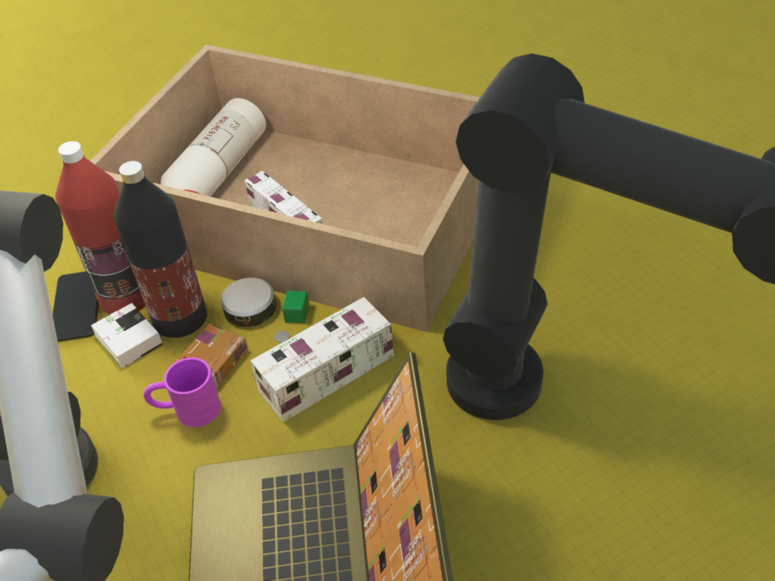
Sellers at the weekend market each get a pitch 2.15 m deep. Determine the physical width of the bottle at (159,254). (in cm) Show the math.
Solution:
Distance from the camera ≈ 136.6 cm
Edge pixels: (128, 258), (185, 239)
Size in the image = √((185 − 128)² + (258 − 239)²) = 60 px
Focal length ≈ 930 px
Actual size = distance from the camera × size in the image ÷ focal length = 136.6 × 60 ÷ 930 = 8.8 cm
